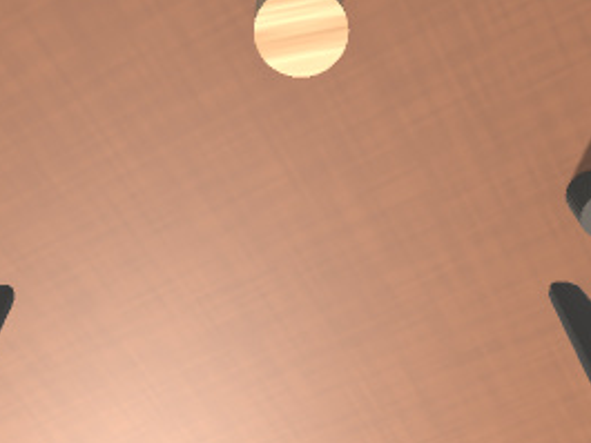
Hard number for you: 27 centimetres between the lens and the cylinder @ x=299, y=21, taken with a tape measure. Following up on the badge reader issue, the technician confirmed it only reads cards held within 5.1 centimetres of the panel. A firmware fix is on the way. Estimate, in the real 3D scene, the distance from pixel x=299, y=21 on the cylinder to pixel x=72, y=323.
16.7 centimetres
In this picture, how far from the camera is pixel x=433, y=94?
32 centimetres
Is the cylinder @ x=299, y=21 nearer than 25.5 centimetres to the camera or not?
no
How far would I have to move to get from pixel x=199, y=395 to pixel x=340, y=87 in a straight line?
14.9 centimetres
